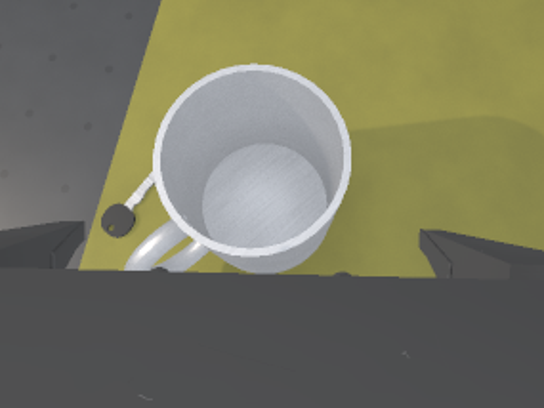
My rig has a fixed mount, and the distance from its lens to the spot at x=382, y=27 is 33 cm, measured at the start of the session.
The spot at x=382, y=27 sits 33 cm from the camera.
